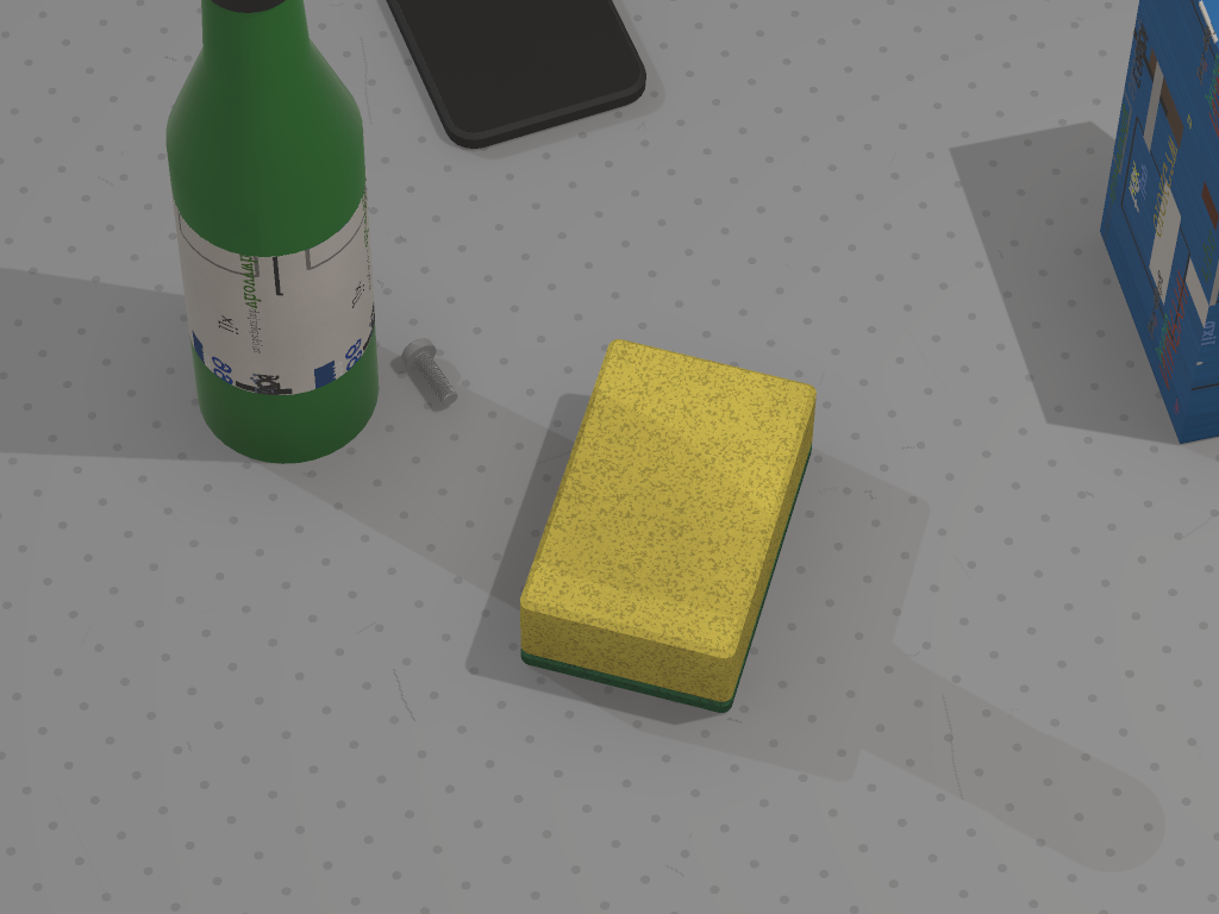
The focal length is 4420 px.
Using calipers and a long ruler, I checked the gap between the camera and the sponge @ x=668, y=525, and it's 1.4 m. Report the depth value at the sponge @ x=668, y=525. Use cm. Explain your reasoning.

Depth = 140.0 cm (as stated)
There's nothing to calculate: the depth is 140.0 cm.
